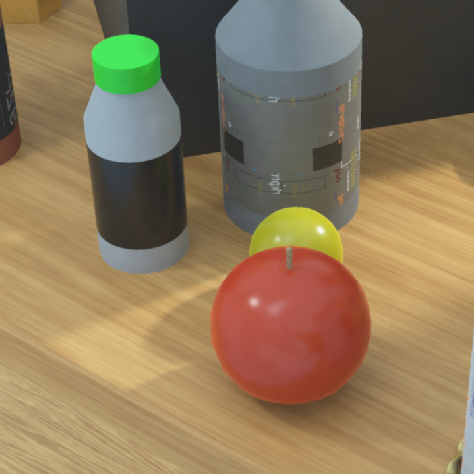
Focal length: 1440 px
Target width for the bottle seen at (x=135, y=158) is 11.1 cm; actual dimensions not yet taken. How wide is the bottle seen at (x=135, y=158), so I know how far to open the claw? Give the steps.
Depth ≈ 66.7 cm
Opposite edges: (88, 159), (182, 148)
Size in the image = √((182 − 88)² + (159 − 148)²) = 95 px
True size = depth × size in the image ÷ focal length = 66.7 × 95 ÷ 1440 = 4.4 cm
